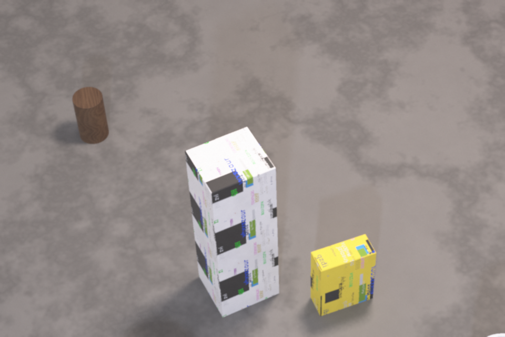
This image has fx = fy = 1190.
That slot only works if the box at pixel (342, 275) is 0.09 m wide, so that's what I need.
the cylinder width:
0.04 m.
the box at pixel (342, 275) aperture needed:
0.08 m.
